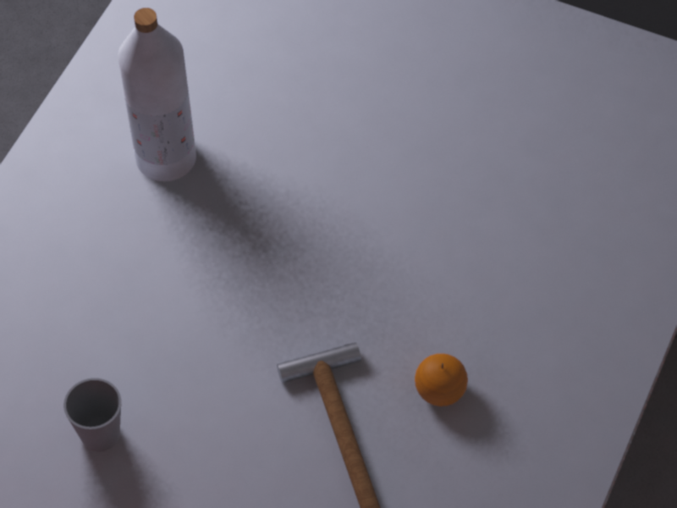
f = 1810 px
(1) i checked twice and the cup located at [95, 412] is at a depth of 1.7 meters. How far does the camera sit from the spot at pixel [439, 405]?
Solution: Depth: 1.7 meters.
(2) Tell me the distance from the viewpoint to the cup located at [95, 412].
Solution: I'll go with the given 1.7 meters.
